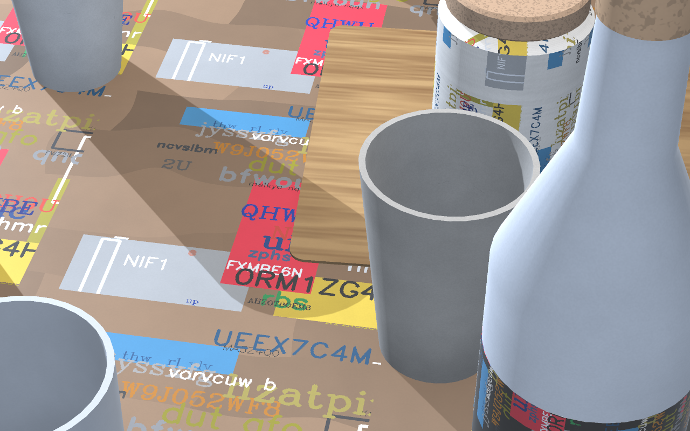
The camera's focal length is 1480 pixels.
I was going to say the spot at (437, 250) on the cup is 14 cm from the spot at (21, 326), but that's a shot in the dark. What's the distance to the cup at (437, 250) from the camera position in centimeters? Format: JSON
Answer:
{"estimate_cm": 63.3}
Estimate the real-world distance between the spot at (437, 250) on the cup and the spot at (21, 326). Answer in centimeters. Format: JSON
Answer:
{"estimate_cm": 17.8}
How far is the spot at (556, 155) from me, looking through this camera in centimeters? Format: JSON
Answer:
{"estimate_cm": 46.7}
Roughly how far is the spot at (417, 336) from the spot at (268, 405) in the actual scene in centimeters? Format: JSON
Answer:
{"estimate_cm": 7.7}
